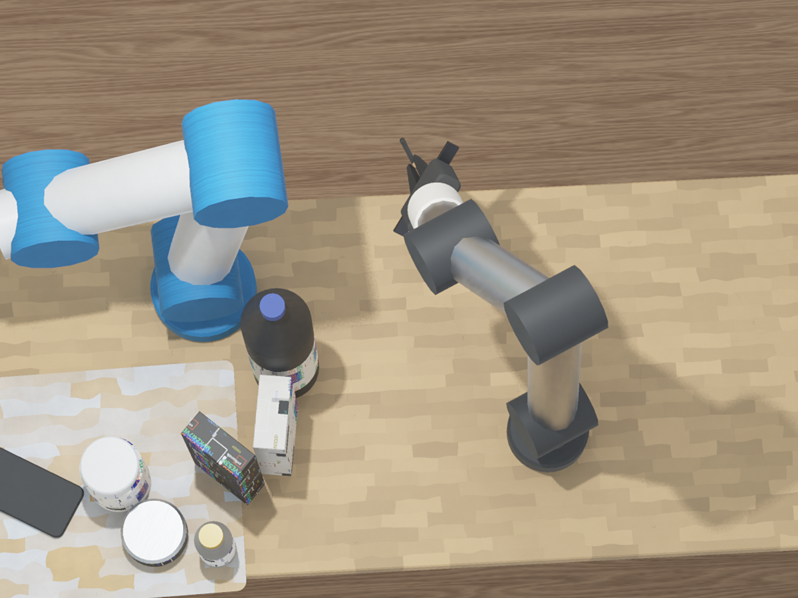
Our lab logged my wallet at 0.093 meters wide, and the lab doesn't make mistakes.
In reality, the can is 0.08 meters wide.
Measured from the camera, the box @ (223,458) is 2.76 meters away.
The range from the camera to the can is 2.9 meters.
